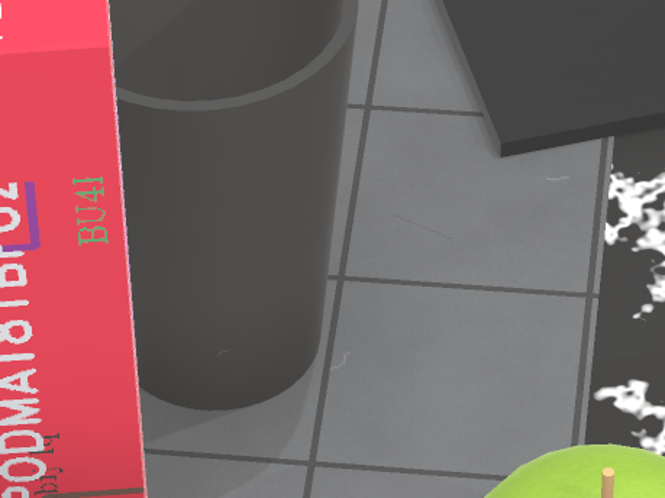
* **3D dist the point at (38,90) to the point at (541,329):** 26.4cm
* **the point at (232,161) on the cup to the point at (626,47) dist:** 17.7cm
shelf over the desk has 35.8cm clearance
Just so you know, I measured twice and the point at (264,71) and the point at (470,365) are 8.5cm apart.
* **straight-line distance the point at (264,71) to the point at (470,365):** 8.5cm
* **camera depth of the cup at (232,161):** 88.7cm
